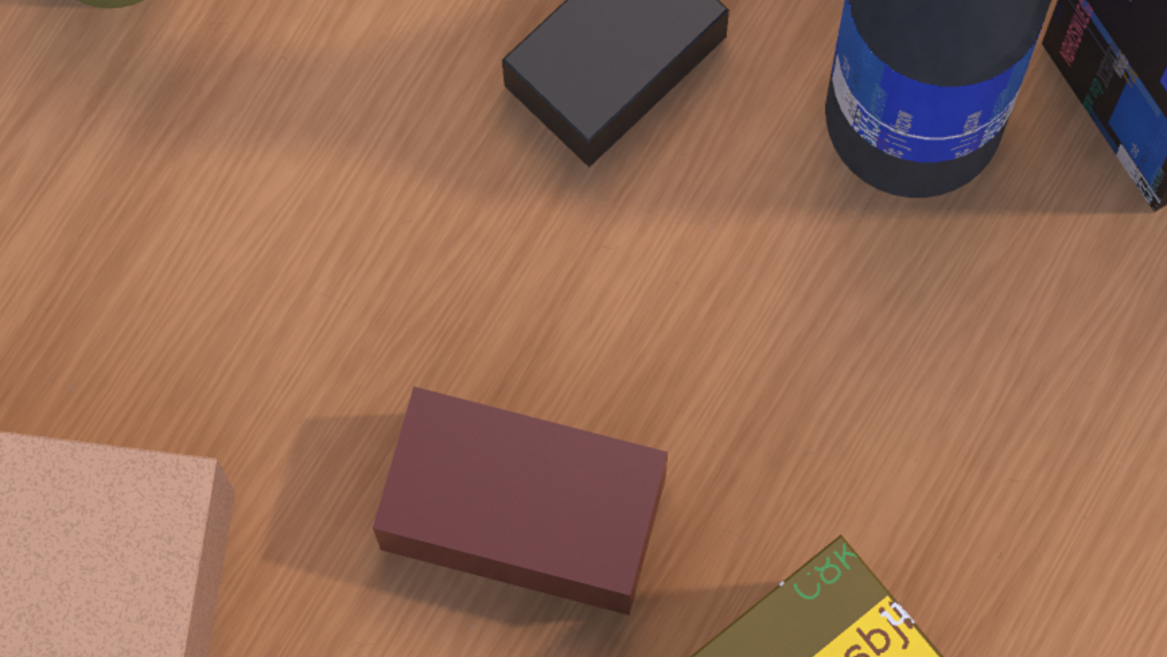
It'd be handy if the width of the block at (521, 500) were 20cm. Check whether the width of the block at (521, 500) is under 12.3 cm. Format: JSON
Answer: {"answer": true}
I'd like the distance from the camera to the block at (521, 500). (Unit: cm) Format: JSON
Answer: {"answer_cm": 103.4}
